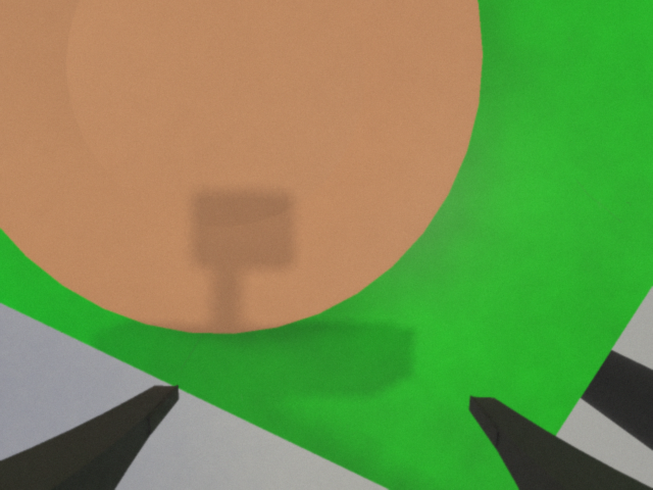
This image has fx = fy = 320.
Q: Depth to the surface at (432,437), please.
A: 191 millimetres
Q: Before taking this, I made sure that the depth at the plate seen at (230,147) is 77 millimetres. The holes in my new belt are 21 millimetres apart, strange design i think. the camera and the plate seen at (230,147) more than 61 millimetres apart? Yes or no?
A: yes
